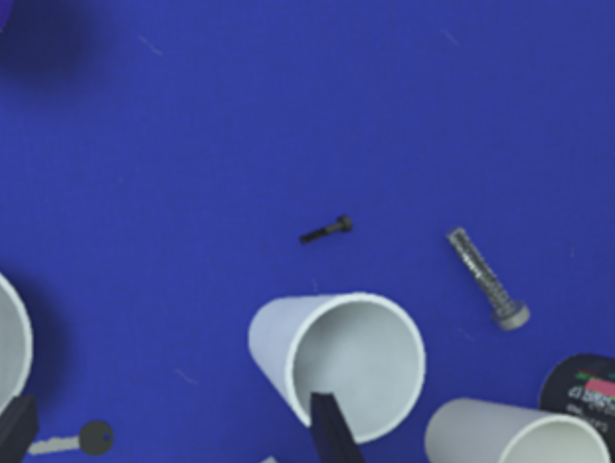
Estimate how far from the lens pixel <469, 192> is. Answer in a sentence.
Along the camera's viewing axis, pixel <469, 192> is 0.408 m out.
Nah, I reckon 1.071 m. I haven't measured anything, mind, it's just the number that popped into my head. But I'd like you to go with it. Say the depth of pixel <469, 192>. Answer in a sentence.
The distance between the lens and pixel <469, 192> is 0.408 m.
